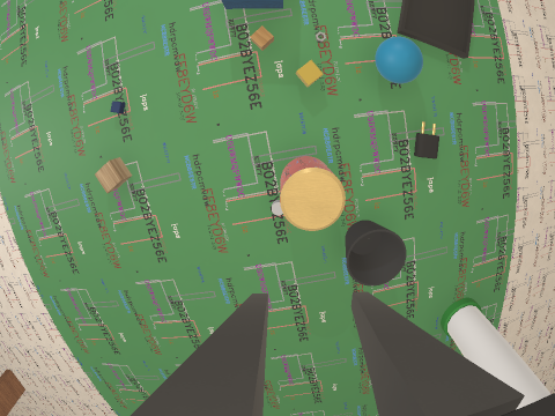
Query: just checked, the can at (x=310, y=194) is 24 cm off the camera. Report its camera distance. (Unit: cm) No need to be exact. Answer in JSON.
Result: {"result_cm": 24}
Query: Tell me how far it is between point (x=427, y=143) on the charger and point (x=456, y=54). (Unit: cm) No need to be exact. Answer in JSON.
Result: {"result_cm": 11}
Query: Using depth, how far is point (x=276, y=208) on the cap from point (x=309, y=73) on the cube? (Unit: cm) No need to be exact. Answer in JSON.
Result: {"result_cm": 14}
